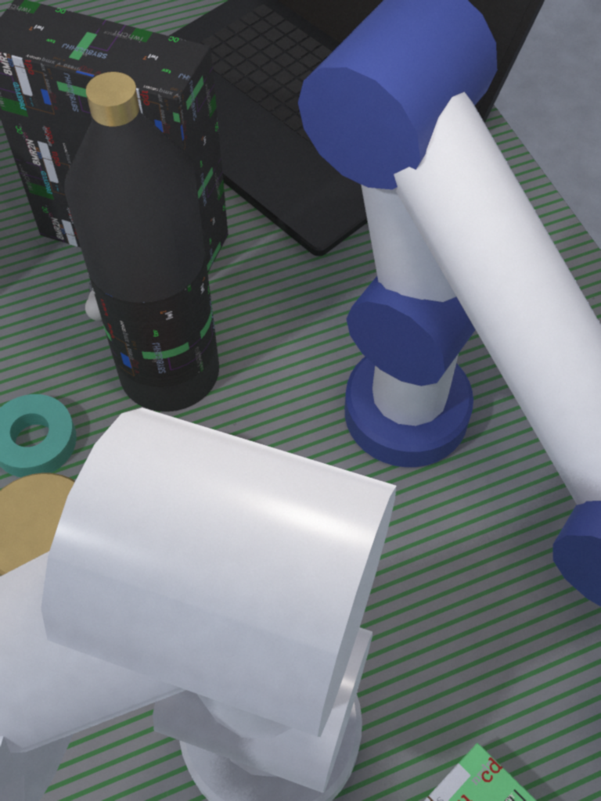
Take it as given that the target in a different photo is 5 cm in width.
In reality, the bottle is 9 cm wide.
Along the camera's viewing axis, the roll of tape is 79 cm out.
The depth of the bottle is 66 cm.
